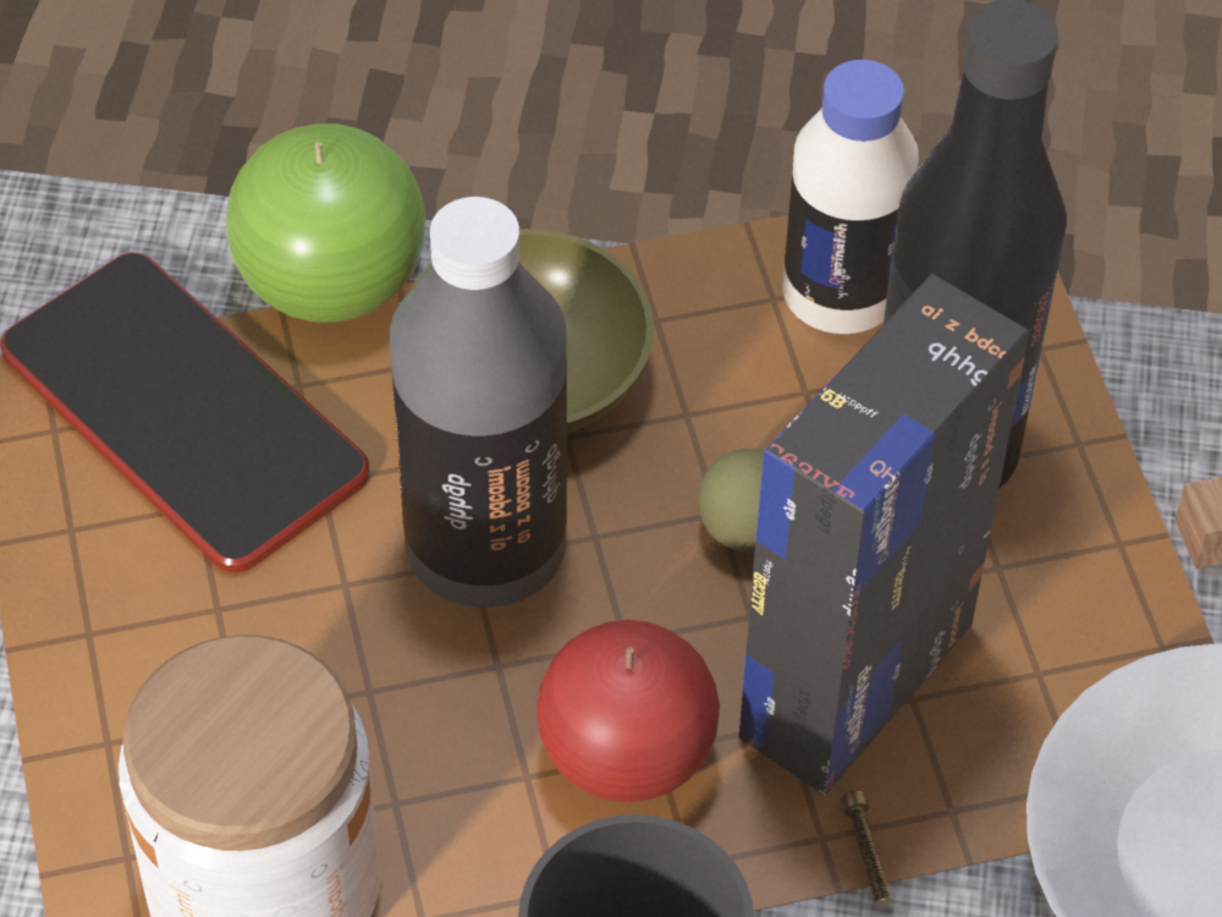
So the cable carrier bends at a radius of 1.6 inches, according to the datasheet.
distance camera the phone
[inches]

48.1

